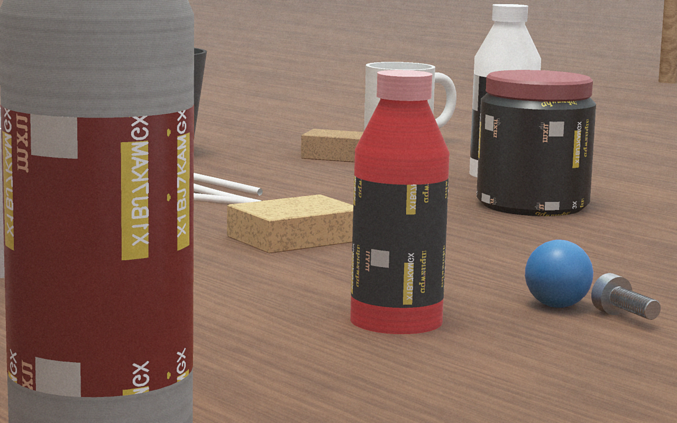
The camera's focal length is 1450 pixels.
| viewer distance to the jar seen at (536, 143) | 109 centimeters. |
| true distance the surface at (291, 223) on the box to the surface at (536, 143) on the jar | 22 centimeters. |
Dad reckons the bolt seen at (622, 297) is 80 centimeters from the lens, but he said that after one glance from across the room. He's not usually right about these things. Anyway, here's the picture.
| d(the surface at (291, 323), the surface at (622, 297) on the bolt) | 19 centimeters. |
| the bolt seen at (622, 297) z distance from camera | 83 centimeters. |
